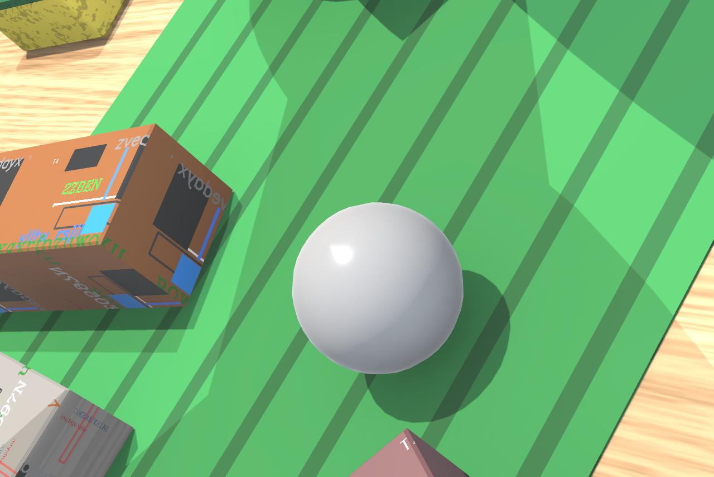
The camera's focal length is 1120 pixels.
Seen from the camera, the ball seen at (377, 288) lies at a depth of 26 centimeters.
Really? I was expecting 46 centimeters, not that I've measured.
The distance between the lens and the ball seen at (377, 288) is 26 centimeters.
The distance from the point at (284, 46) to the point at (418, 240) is 16.4 centimeters.
